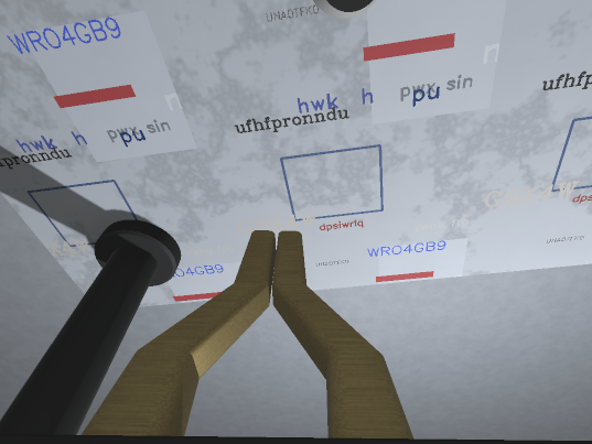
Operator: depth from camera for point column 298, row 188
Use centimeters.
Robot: 35.4 cm from the camera.
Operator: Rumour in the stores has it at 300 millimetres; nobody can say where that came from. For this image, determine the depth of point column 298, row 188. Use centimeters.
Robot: Somewhere near 35.4 cm.
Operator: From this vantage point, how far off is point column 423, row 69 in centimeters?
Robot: I'd say 27.5 cm.
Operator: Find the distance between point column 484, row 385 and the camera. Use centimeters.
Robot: 196.6 cm or so.
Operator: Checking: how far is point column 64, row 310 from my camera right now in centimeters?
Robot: I'd estimate 165.4 cm.
